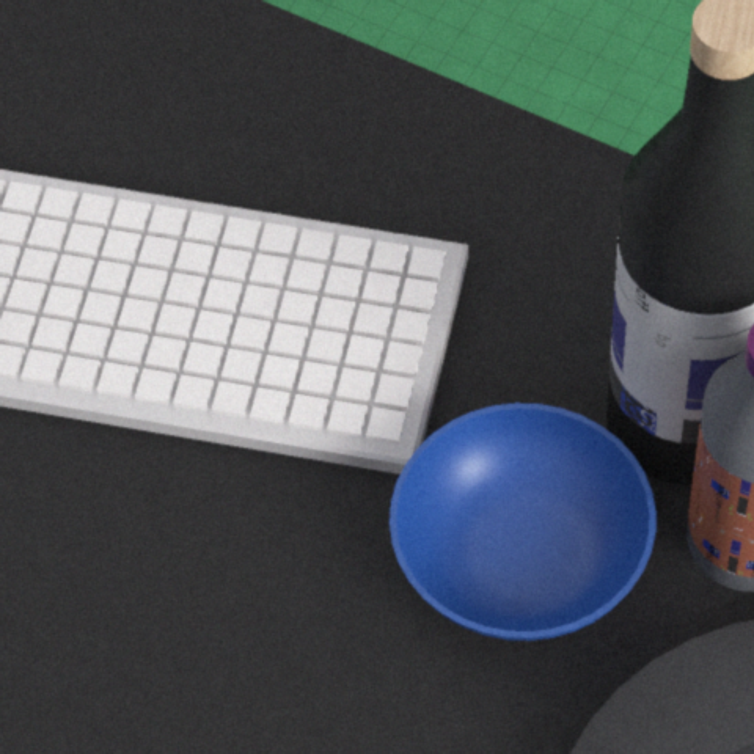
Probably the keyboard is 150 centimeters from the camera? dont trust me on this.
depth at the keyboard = 128.5 centimeters
